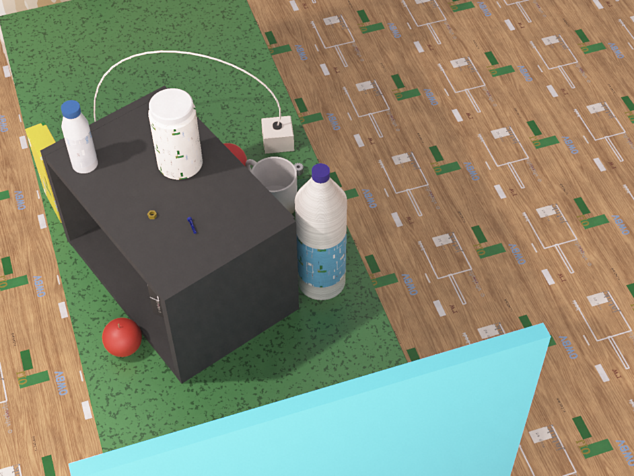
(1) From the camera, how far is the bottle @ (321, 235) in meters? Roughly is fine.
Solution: 1.9 m
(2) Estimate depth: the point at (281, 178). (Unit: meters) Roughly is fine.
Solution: 2.2 m
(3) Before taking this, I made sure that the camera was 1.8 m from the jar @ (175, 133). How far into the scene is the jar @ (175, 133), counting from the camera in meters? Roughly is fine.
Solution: 1.8 m
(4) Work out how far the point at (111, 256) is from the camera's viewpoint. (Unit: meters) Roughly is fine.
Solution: 2.1 m
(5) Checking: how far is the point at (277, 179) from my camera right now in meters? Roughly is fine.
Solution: 2.2 m
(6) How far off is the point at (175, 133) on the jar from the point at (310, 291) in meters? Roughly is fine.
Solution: 0.4 m
